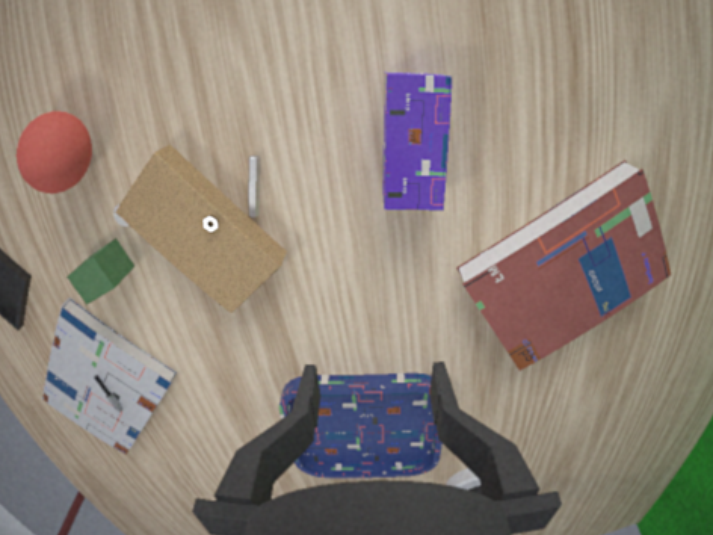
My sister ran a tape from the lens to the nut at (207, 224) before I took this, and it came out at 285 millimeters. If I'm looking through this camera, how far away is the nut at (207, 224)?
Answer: 285 millimeters
